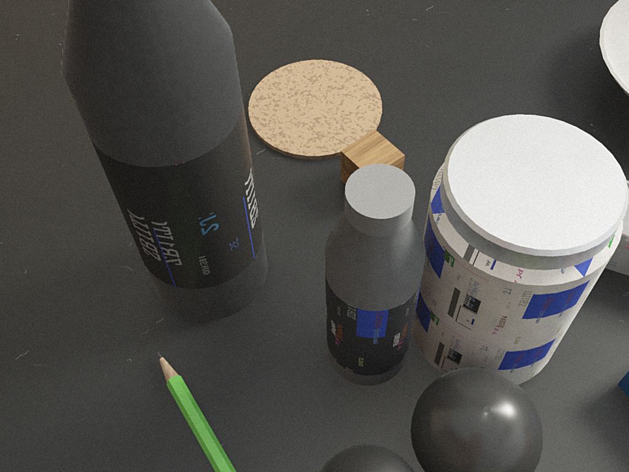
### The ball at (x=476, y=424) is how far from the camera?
33 centimeters.

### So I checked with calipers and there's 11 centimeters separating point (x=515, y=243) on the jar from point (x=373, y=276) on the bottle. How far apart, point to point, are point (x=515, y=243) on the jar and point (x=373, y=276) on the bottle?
11 centimeters.

